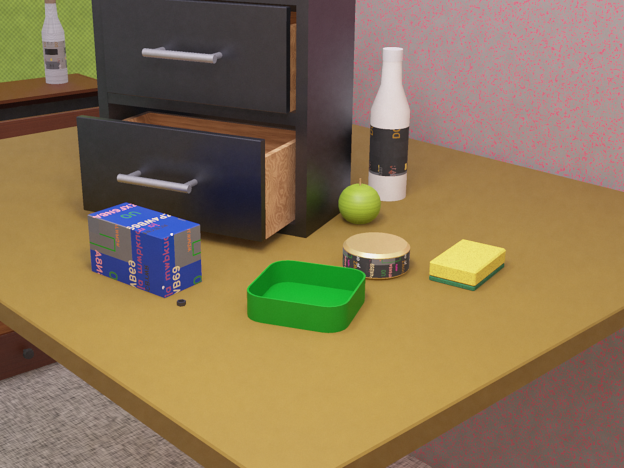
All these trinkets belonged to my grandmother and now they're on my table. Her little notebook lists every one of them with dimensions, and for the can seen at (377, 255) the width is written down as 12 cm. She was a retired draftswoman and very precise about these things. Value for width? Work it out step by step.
Real size ~ 12.0 cm (your figure)
Answer: 12.0 cm
